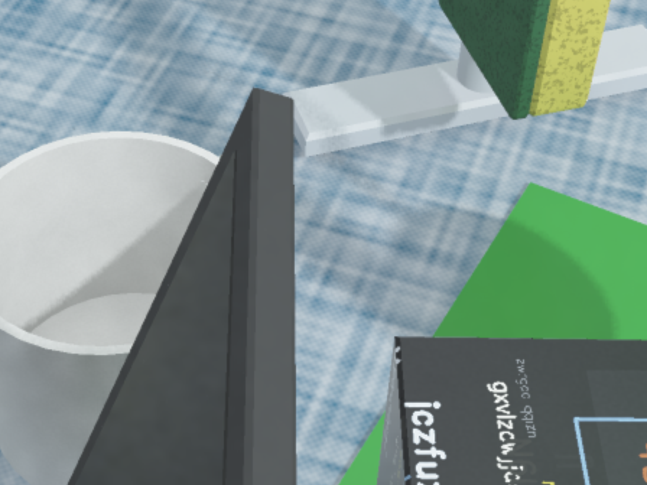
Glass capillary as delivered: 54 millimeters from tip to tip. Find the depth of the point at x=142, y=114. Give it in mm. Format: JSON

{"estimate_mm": 537}

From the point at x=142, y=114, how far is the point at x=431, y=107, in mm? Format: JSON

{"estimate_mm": 116}

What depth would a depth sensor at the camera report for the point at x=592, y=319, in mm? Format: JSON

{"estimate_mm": 467}

